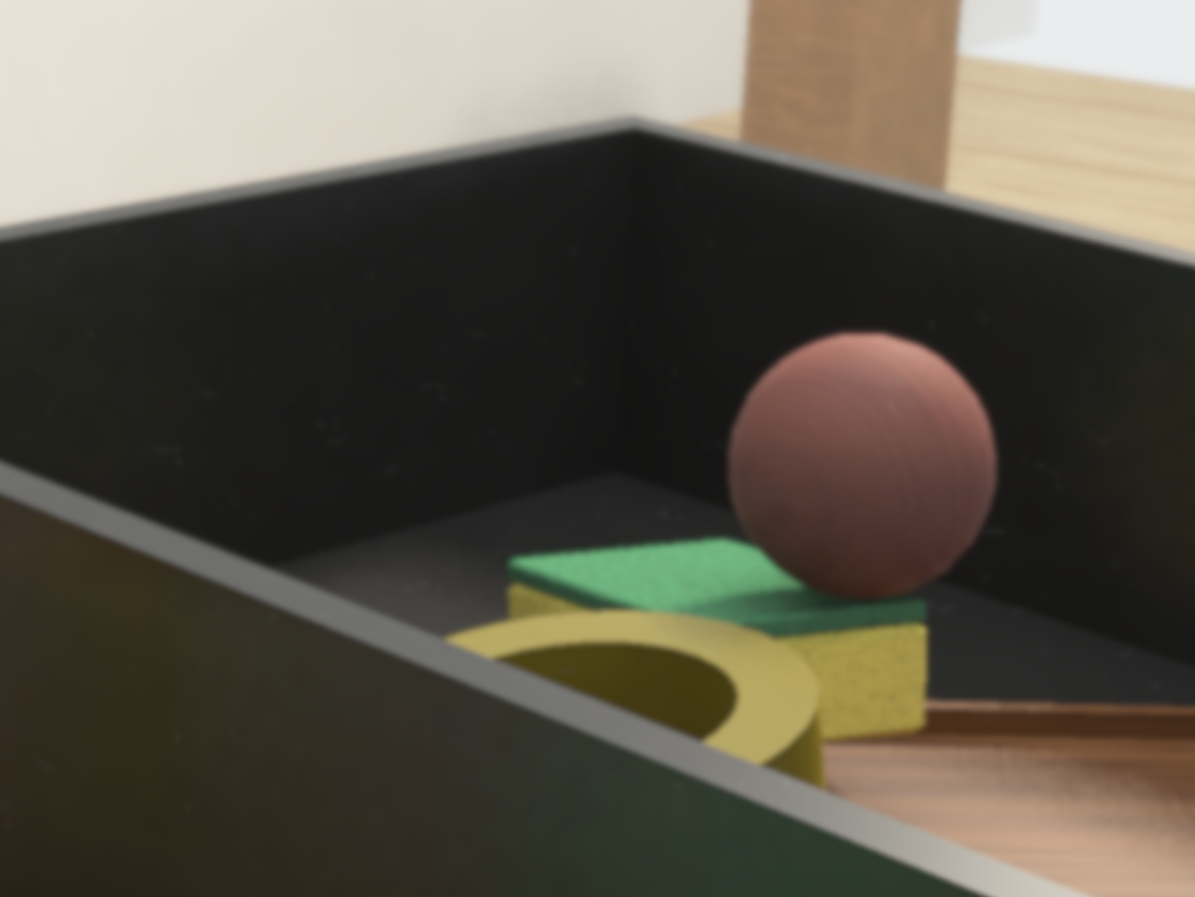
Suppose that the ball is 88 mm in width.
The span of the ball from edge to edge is 88 mm.
